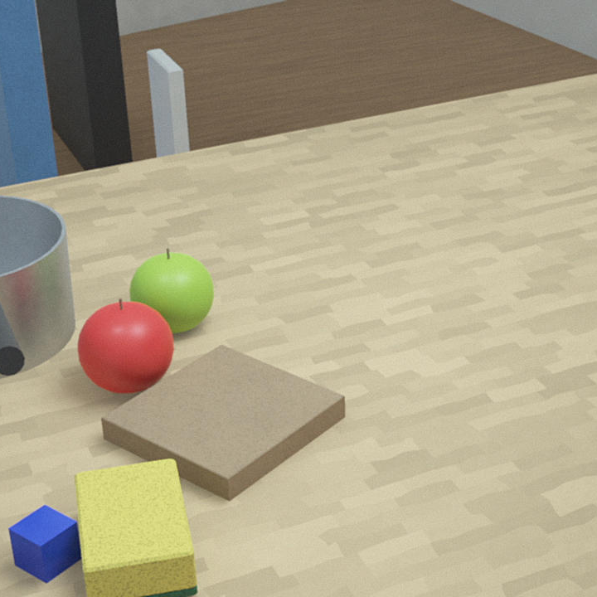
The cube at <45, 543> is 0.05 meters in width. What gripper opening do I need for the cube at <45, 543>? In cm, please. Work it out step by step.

Physical size = 5.0 cm, as given
No estimate is needed, so the answer is 5.0 cm.
